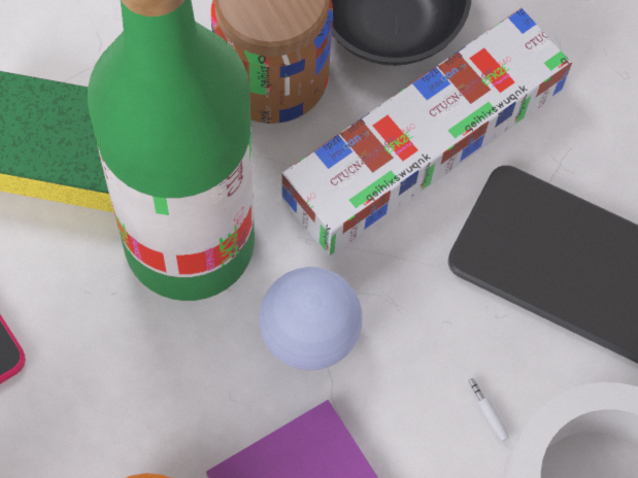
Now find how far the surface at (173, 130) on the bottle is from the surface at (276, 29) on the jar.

16.3 cm

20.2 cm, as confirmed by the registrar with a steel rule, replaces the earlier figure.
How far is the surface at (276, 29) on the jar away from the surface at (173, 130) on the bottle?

20.2 cm

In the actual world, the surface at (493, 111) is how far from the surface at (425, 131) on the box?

5.1 cm

